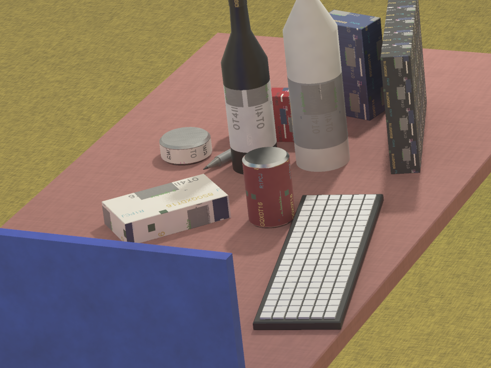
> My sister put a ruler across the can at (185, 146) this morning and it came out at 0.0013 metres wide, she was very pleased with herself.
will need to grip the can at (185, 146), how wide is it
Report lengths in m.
I think there's been a mix-up: it looks like 0.08 metres, not 0.0013 metres.
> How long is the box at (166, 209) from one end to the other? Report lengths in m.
Roughly 0.19 metres
